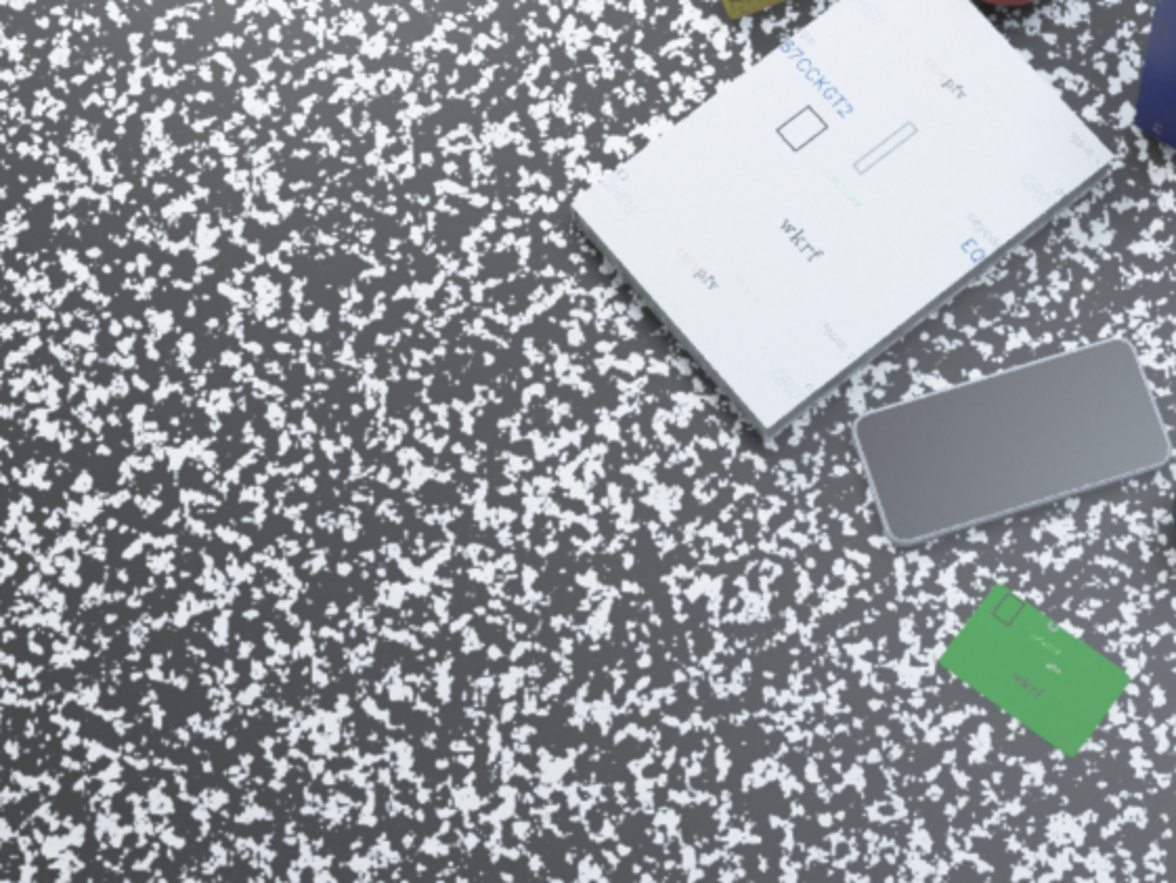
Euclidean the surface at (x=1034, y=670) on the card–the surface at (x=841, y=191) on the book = 0.28 meters
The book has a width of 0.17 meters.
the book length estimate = 0.25 meters
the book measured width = 0.17 meters
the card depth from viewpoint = 2.18 meters
